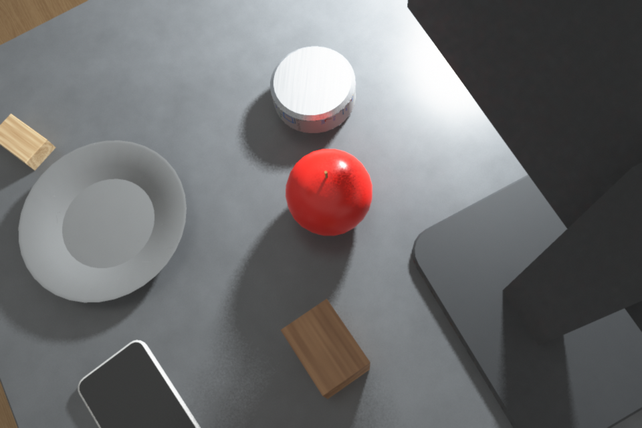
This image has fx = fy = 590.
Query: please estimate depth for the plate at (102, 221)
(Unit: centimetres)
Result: 58 centimetres
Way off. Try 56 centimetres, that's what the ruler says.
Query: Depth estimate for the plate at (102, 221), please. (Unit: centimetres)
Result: 56 centimetres
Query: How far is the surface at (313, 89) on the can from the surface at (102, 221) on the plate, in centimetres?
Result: 24 centimetres
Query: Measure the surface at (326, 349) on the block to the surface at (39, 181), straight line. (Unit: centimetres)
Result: 33 centimetres
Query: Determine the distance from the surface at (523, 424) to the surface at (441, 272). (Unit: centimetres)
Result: 14 centimetres
